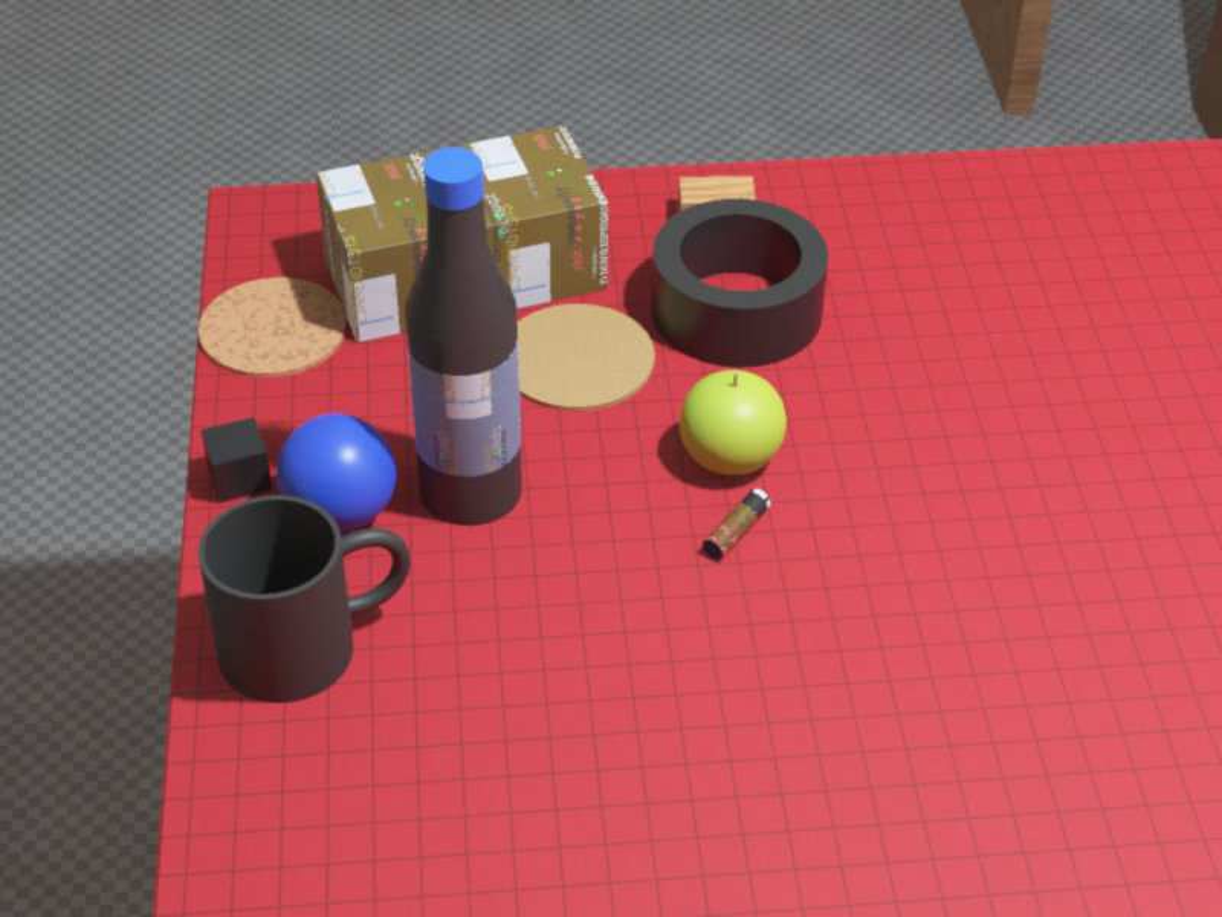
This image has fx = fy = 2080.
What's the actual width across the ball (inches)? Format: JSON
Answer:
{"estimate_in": 2.6}
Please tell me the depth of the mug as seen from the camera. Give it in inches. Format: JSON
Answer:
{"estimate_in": 41.6}
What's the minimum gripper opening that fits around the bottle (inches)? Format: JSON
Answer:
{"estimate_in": 2.3}
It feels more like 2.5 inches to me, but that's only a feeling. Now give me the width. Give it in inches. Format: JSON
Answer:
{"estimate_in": 2.3}
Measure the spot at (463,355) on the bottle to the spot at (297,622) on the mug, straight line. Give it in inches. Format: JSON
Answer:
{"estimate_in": 6.5}
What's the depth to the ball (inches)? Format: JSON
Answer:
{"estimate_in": 44.9}
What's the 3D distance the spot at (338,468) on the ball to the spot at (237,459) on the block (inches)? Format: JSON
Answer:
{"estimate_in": 3}
